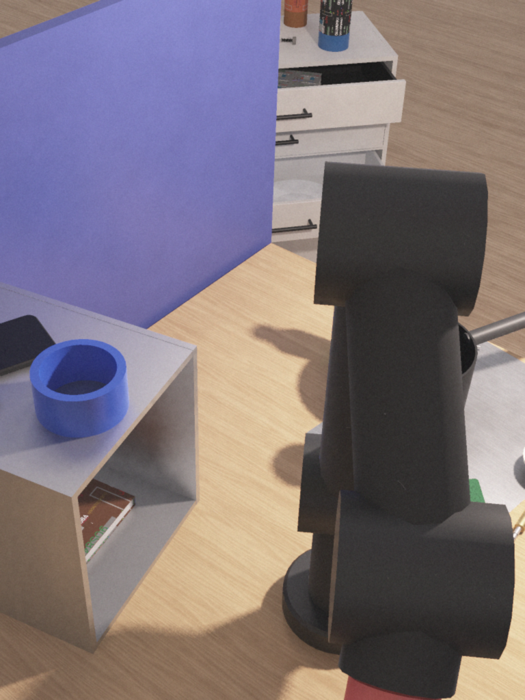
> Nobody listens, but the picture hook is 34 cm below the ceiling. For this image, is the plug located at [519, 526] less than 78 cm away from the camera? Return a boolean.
false
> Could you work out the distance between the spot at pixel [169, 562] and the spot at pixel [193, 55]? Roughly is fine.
67 cm
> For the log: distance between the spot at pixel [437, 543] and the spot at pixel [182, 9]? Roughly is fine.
90 cm
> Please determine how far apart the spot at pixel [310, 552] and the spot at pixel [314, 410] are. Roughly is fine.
28 cm
